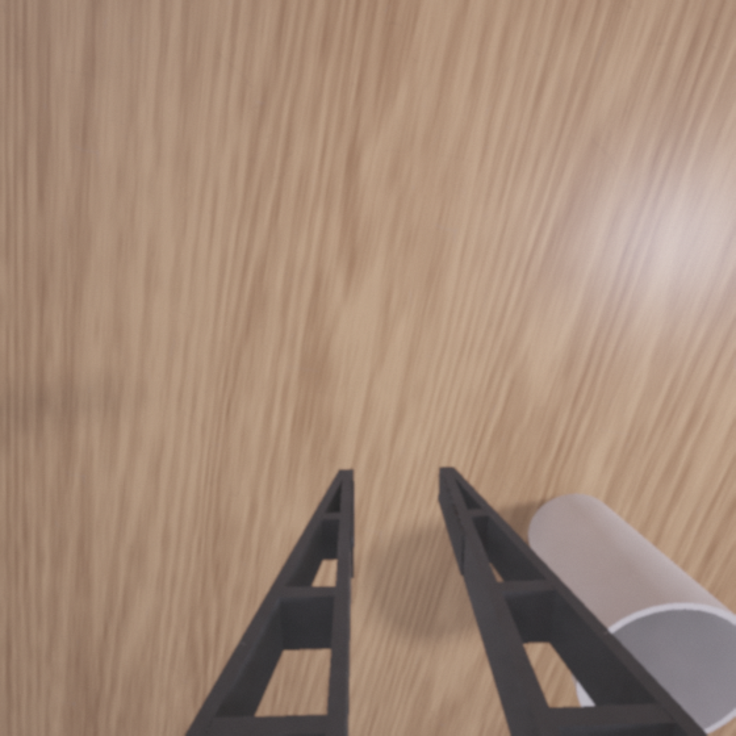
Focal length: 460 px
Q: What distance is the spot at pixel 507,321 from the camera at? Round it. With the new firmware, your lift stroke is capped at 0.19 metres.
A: ~0.27 metres.
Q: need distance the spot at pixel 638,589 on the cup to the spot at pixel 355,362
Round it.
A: ~0.18 metres.
